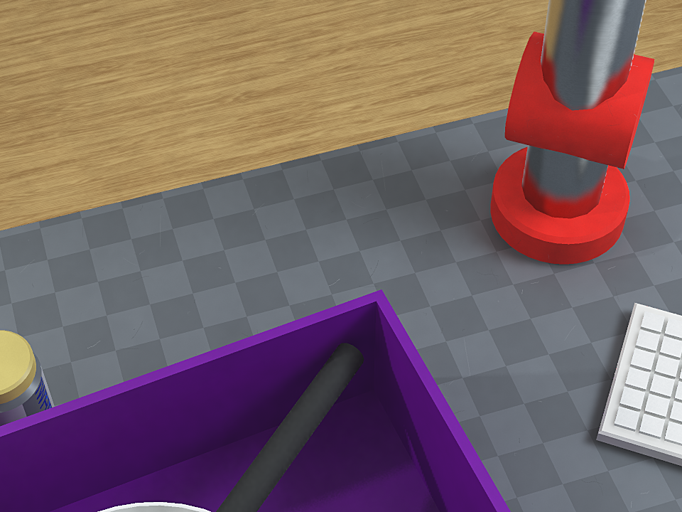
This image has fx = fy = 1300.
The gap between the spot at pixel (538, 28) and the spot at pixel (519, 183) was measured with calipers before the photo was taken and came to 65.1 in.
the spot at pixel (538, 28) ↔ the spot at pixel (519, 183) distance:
65.1 in
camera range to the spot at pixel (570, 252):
54.2 in
